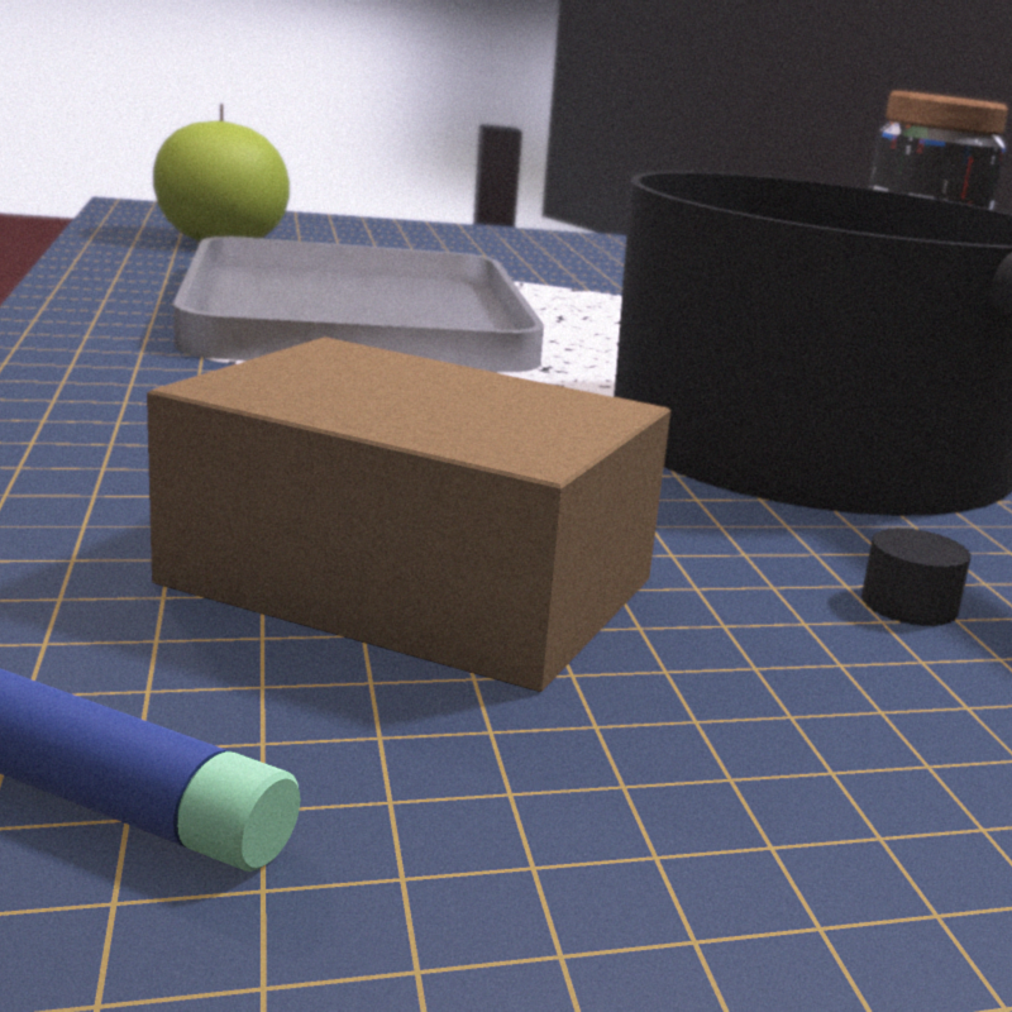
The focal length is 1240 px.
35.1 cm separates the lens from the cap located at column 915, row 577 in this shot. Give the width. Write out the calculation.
Distance ≈ 35.1 cm (given)
Edges: (866, 567), (963, 586)
Apparent size = √((963 - 866)² + (586 - 567)²) = 99 px
Real size = distance × apparent size / focal length = 35.1 × 99 / 1240 = 2.8 cm
